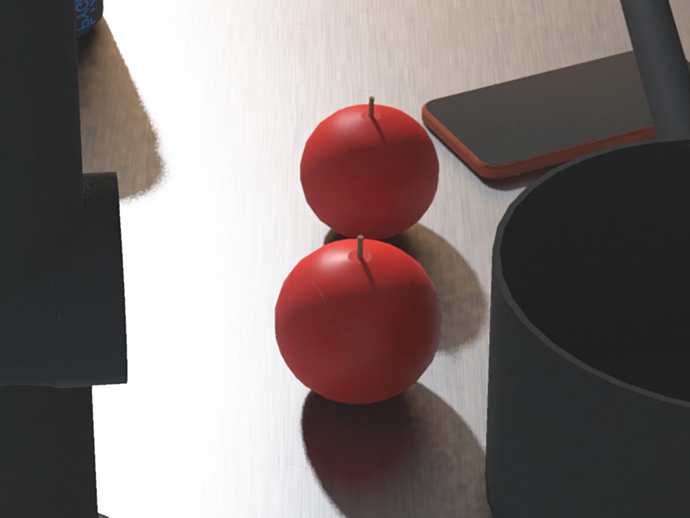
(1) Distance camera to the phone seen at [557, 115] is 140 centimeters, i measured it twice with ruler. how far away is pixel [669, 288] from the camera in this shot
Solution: The camera is separated from pixel [669, 288] by 119.6 centimeters.
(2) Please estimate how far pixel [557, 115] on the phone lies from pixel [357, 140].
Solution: A straight line from pixel [557, 115] on the phone to pixel [357, 140] would be 17.8 centimeters long.
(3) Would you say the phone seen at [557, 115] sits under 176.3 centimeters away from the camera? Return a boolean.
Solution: true
